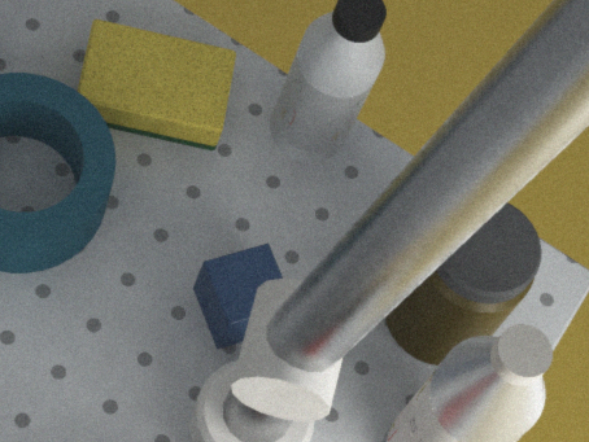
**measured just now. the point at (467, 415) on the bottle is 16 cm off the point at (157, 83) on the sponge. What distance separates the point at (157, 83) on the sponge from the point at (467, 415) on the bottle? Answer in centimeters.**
16

